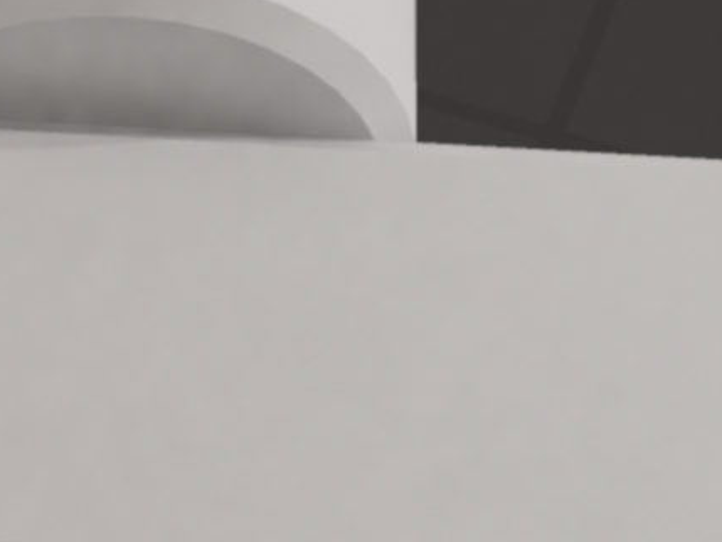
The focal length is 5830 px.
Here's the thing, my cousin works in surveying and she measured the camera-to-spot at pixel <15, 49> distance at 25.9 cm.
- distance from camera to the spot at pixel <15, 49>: 25.9 cm
